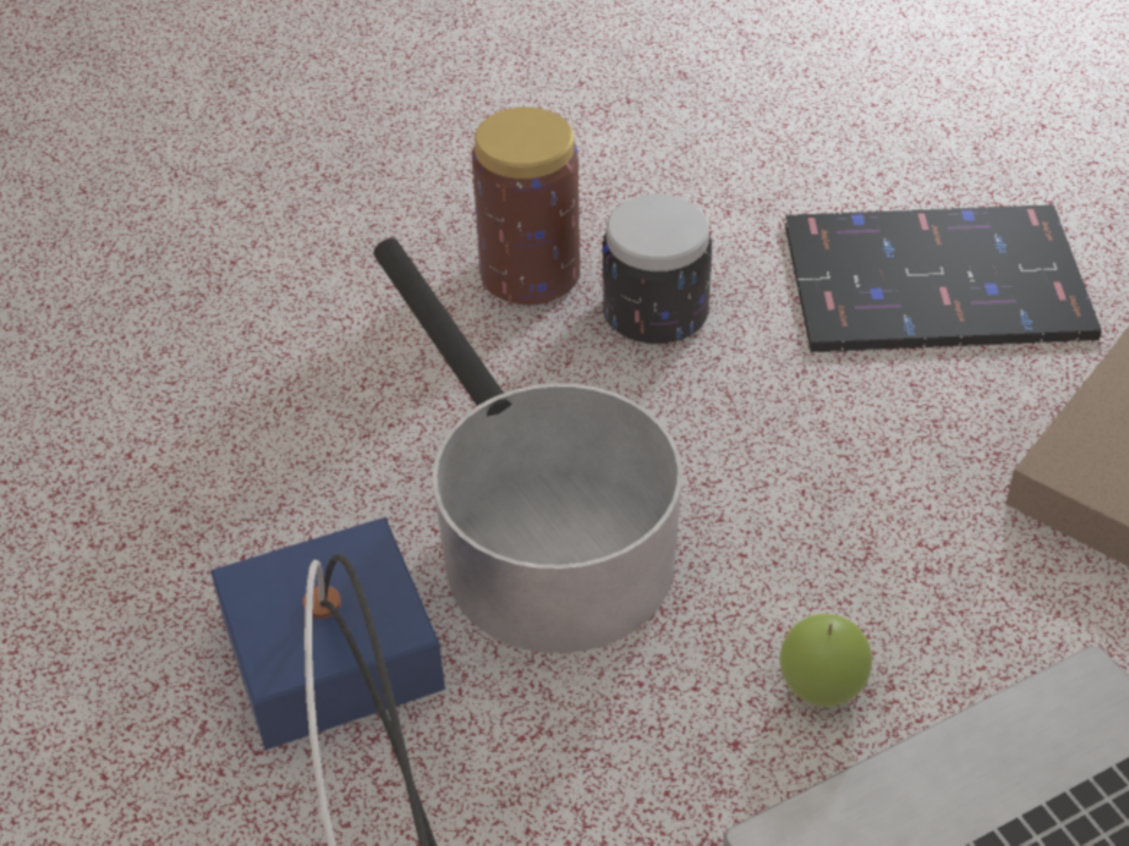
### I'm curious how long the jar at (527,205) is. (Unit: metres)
It comes to about 0.16 m.

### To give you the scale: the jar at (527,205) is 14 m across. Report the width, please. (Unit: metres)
Roughly 0.08 m. The 14 m figure must have the wrong number or unit.

